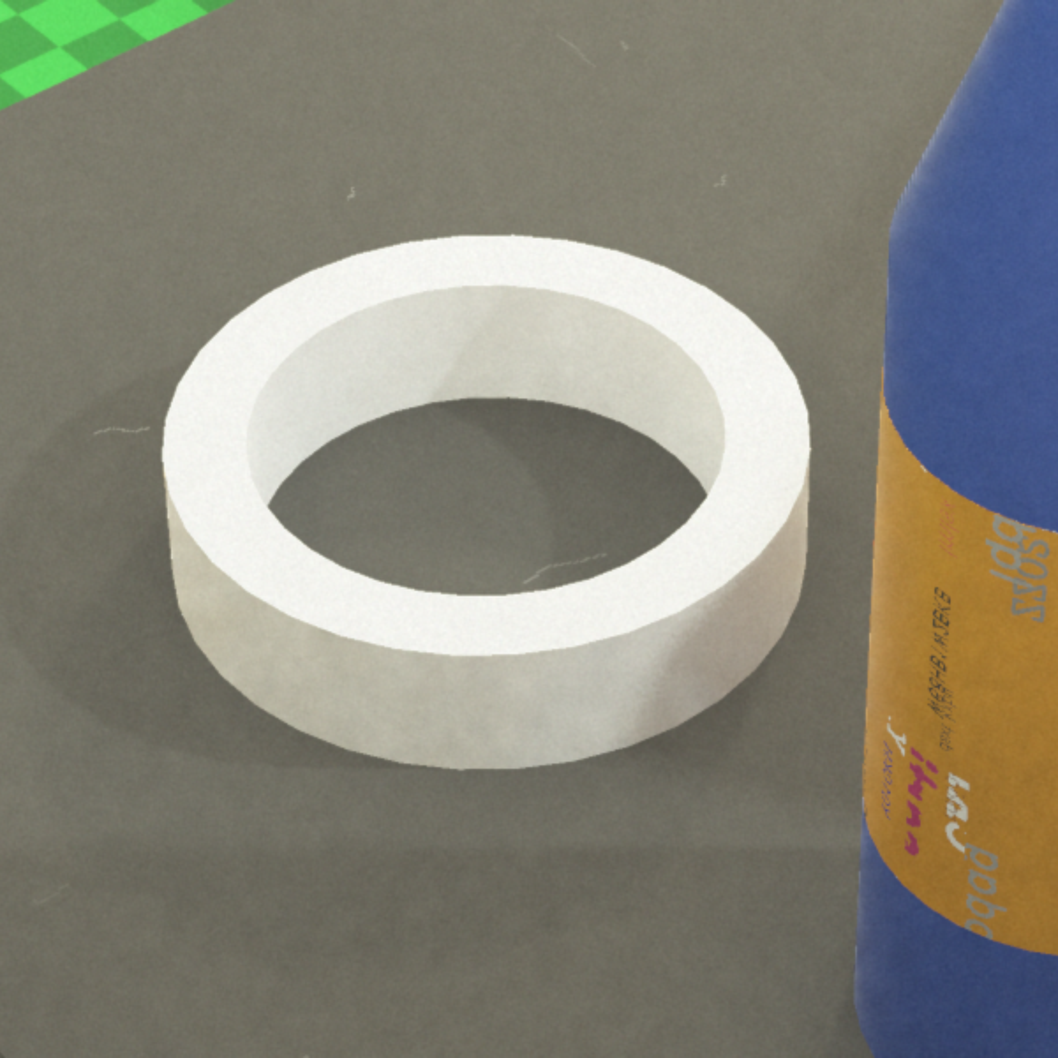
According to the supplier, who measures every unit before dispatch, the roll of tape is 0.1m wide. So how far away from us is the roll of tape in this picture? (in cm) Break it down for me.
Real size = 10.0 cm (your figure)
Edges: (166, 502), (806, 502)
Size in pixels = 806 − 166 = 640 px
Focal length ≈ 4670 px
Distance from the camera = focal length × real size ÷ size in pixels = 4670 × 10.0 ÷ 640 = 73.0 cm
